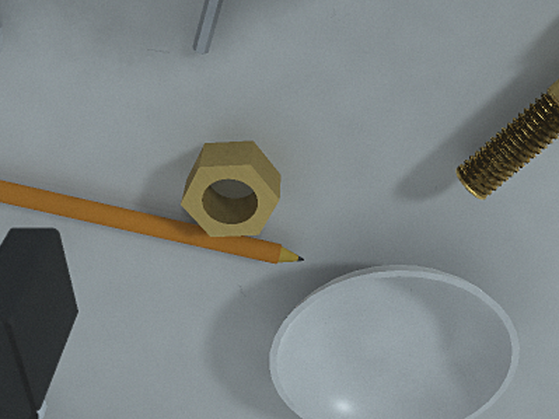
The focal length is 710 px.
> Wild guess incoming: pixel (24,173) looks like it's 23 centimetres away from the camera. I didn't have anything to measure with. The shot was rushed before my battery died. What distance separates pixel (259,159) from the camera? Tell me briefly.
It's roughly 26 centimetres from the lens.
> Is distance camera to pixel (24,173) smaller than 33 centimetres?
yes
